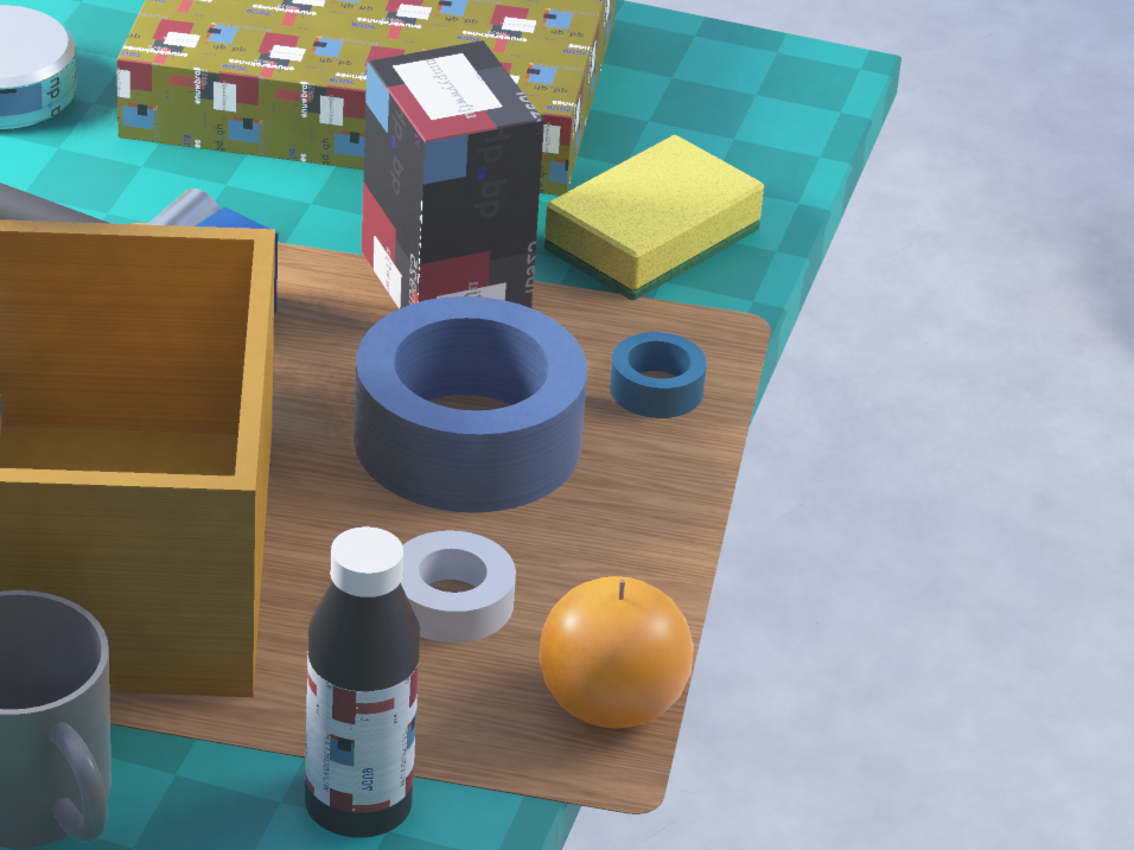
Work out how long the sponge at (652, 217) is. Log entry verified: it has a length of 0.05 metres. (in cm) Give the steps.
True size ≈ 5.0 cm (as stated)
There's nothing to calculate: the length is 5.0 cm.
